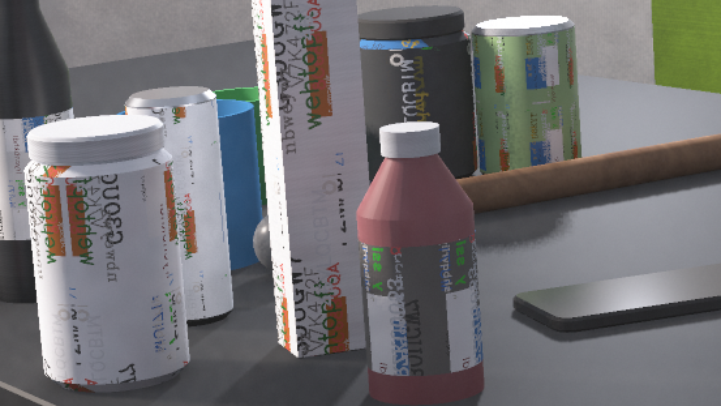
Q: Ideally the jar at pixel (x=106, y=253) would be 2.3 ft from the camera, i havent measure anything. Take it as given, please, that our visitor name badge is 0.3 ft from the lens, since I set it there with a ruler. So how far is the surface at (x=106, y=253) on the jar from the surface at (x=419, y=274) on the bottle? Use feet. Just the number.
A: 0.6
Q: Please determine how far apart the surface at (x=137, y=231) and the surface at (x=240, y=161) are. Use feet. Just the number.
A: 1
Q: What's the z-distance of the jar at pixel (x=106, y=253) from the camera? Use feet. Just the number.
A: 4.5
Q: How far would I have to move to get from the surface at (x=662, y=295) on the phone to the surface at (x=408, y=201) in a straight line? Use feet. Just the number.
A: 0.8
